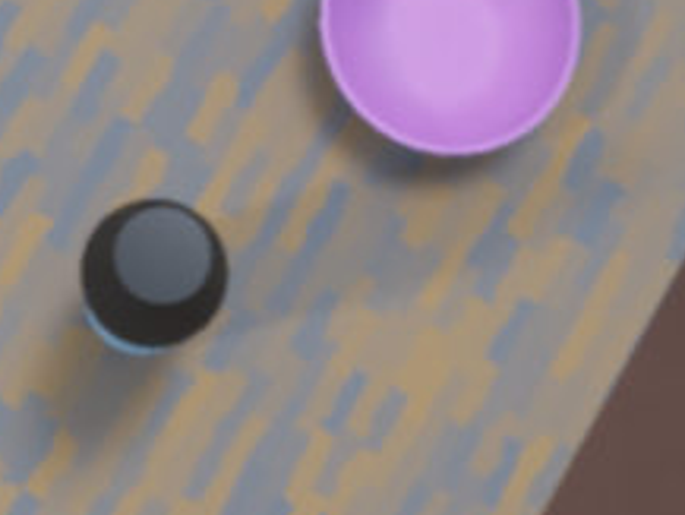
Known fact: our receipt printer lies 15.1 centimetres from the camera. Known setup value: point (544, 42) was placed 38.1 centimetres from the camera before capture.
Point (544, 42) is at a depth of 38.1 centimetres.
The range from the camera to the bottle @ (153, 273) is 23.7 centimetres.
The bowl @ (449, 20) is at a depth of 38.5 centimetres.
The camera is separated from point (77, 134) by 35.4 centimetres.
